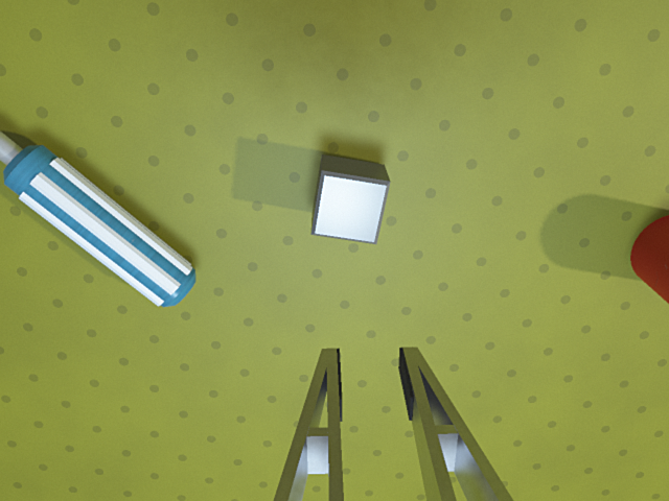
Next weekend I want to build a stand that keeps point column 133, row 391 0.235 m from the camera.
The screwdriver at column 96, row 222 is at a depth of 0.211 m.
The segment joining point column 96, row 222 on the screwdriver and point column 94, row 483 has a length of 0.156 m.
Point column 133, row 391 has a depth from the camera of 0.267 m.
